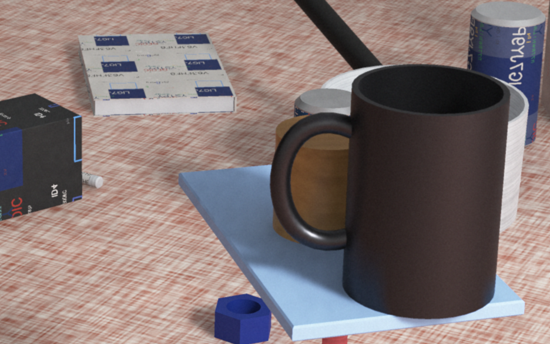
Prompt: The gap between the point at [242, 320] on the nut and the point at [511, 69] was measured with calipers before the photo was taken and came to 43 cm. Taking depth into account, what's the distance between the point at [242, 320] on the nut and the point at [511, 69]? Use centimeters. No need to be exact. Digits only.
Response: 43

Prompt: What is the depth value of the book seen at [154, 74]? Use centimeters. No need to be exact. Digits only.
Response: 175

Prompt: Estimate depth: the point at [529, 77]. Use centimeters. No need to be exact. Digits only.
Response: 162

